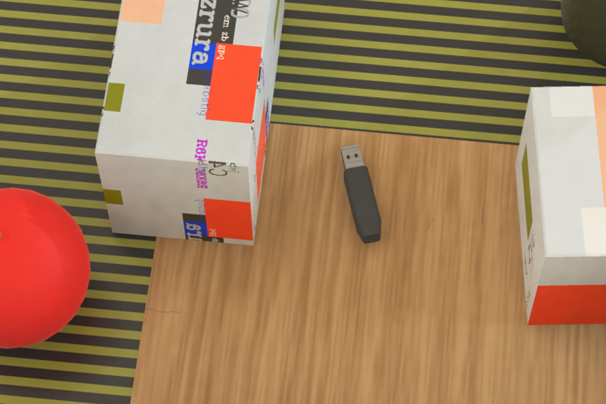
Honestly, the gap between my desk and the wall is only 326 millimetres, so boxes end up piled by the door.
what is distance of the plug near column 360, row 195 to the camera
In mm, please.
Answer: Roughly 792 millimetres from the viewpoint.
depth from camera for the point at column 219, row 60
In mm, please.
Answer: 751 millimetres, roughly.
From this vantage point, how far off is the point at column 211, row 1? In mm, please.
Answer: 763 millimetres.
